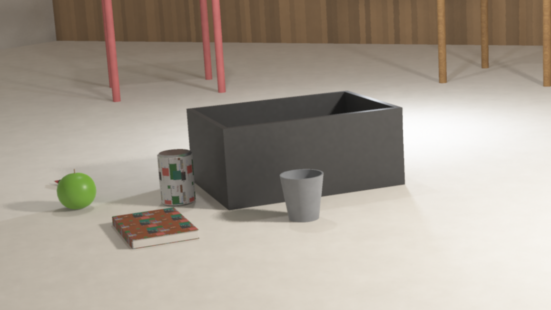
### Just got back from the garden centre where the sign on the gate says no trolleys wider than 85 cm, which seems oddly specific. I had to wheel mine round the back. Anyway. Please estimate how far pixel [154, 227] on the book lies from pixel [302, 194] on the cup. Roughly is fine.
29 cm

